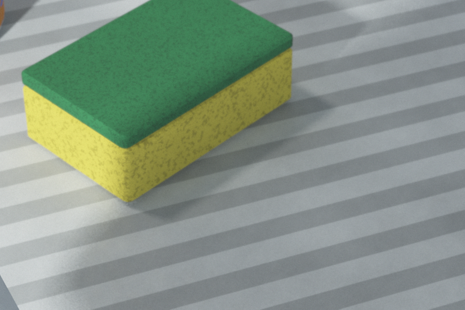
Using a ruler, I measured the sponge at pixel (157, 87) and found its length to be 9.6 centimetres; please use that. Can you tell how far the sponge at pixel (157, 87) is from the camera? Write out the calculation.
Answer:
Actual span ≈ 9.6 cm (as stated)
Endpoints: (52, 152), (261, 16)
Span in the image = sqrt((261 - 52)^2 + (152 - 16)^2) = 249 px
Focal length ≈ 1540 px
Depth = focal length * actual span / span in the image = 1540 * 9.6 / 249 = 59.4 cm
